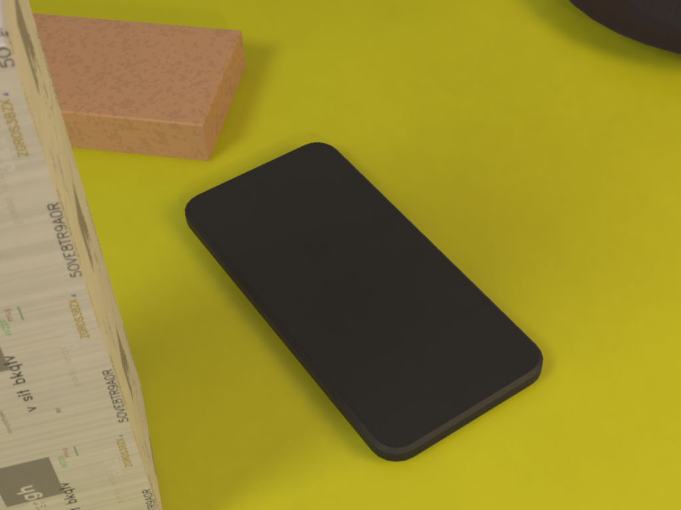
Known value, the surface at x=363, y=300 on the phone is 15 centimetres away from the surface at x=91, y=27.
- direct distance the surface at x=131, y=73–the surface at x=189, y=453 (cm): 14
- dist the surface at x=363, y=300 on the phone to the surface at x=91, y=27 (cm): 15
